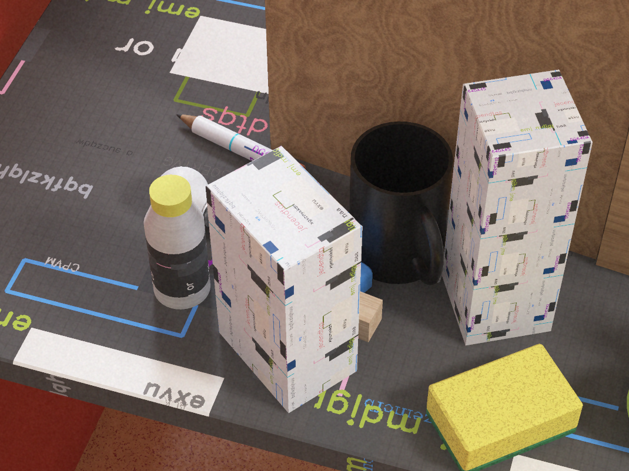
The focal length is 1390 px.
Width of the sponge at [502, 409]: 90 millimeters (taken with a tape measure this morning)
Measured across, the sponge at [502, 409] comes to 90 millimeters.
